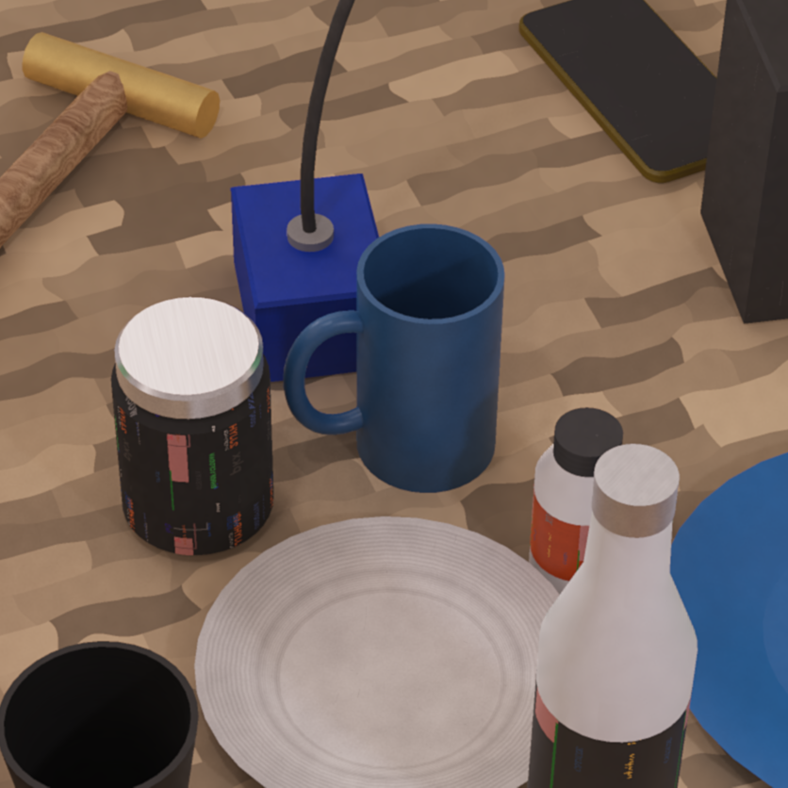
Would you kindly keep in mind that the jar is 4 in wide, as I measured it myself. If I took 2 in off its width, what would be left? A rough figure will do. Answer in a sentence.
That would be 2 in.

